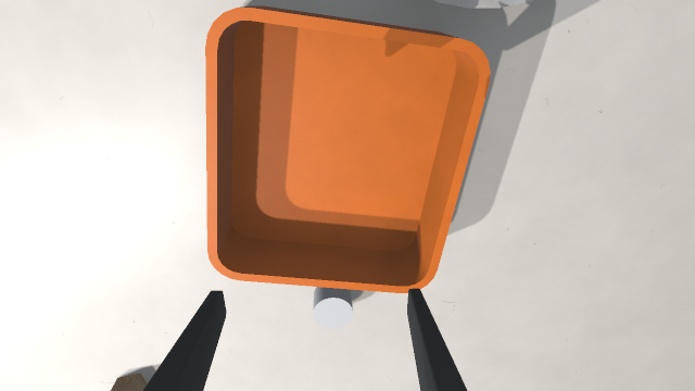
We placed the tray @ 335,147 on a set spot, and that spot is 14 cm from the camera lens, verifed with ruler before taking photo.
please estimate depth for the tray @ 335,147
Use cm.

14

